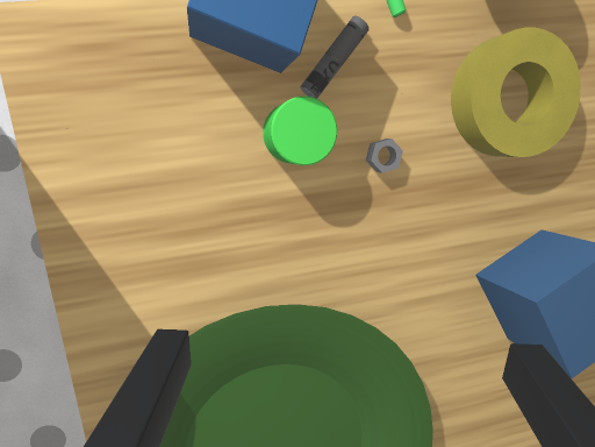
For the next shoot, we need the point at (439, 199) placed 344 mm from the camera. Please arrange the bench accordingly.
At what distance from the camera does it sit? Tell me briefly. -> About 253 mm.
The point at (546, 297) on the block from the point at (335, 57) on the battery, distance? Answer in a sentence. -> It comes to 157 mm.
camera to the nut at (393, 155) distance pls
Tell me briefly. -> Approximately 237 mm.
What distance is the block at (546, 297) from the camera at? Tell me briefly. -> 218 mm.
